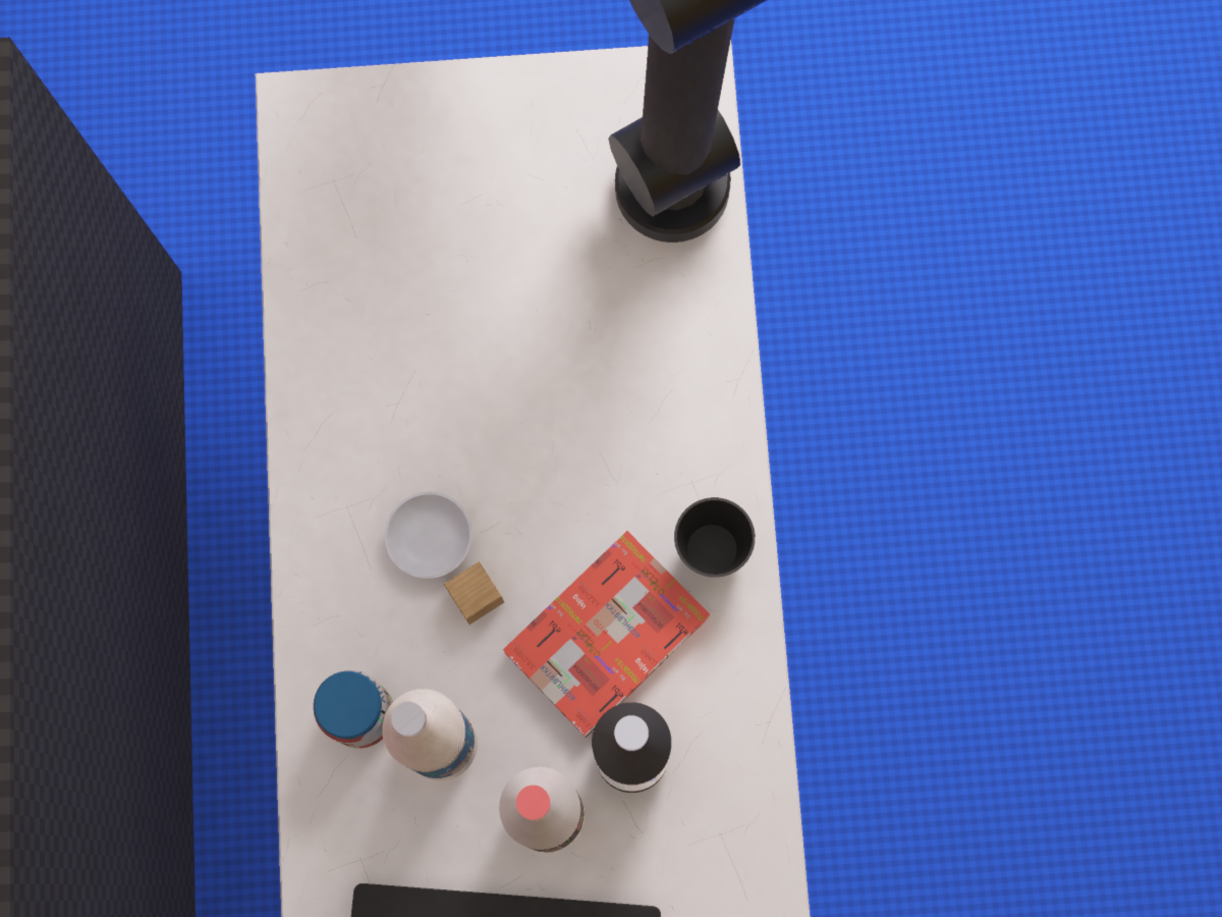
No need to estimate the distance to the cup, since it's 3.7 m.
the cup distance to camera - 3.7 m
